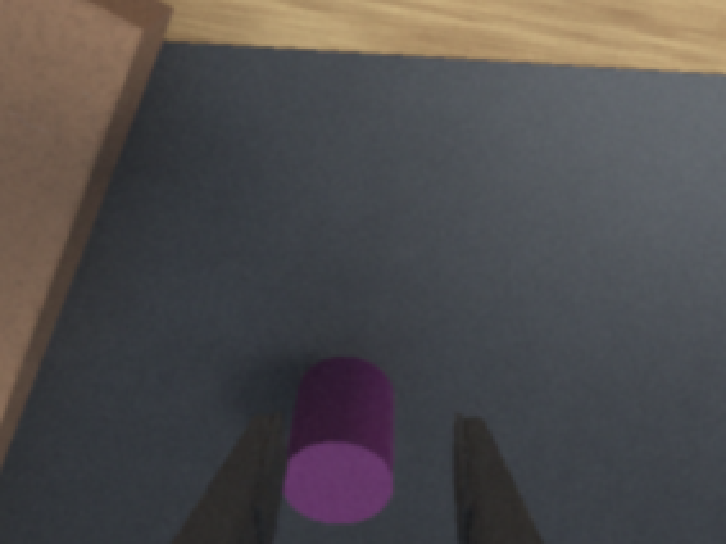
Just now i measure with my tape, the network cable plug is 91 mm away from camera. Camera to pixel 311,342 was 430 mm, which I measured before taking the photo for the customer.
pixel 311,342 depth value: 430 mm.
